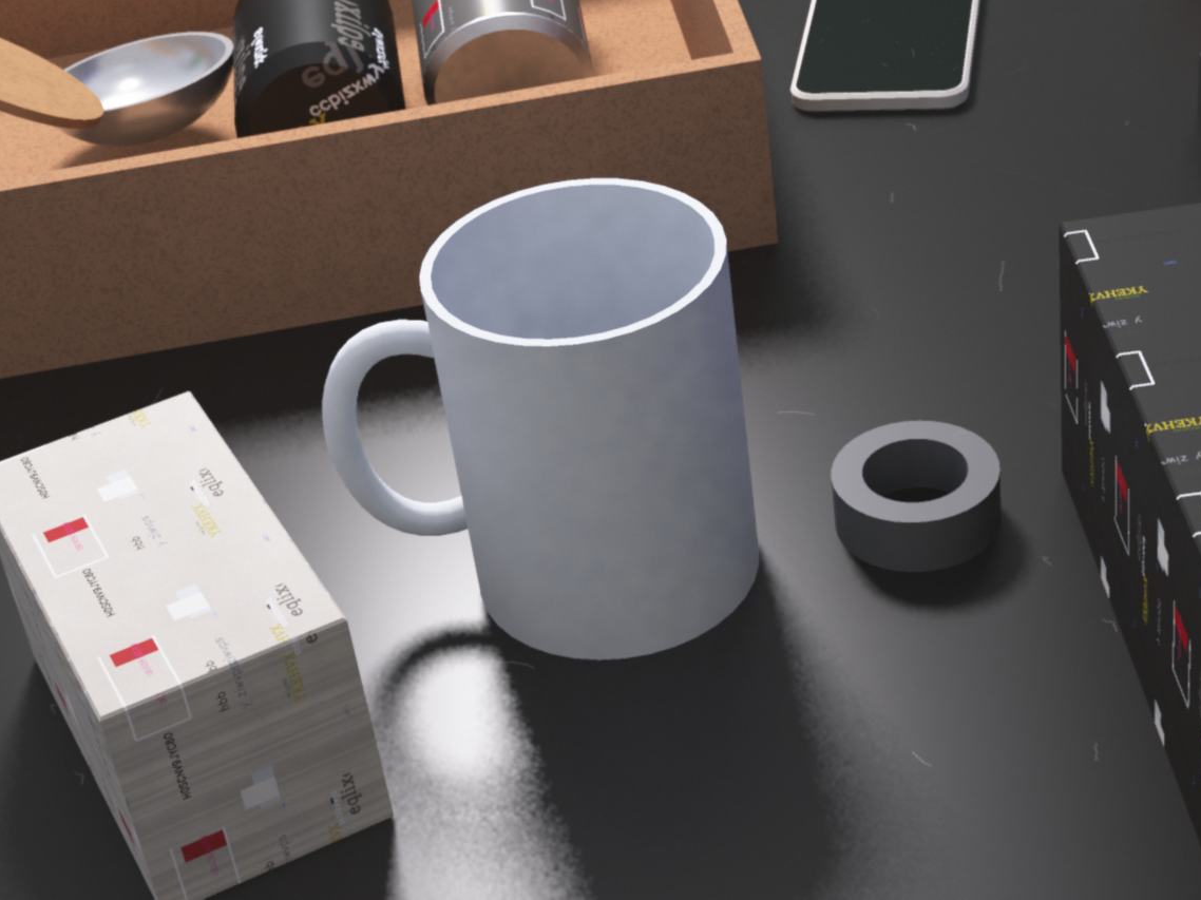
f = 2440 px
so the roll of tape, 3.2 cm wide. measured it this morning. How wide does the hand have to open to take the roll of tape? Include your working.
Physical size = 3.2 cm (from the question)
No estimate is needed, so the answer is 3.2 cm.
